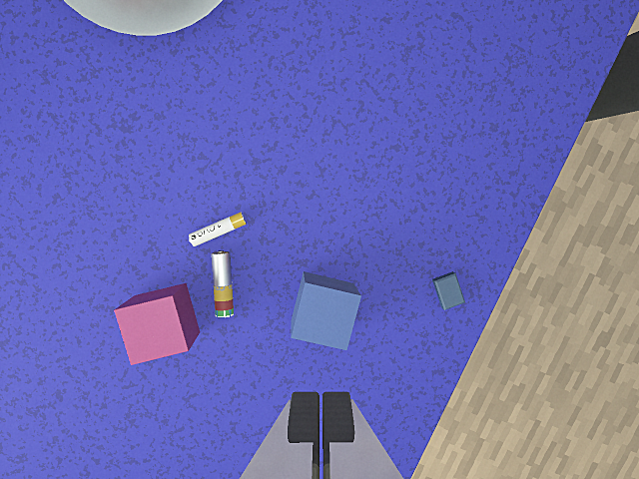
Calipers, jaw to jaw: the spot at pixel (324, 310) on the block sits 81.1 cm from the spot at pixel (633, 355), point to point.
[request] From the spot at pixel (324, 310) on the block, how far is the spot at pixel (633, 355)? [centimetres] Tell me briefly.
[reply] Straight line: 81.1 cm.
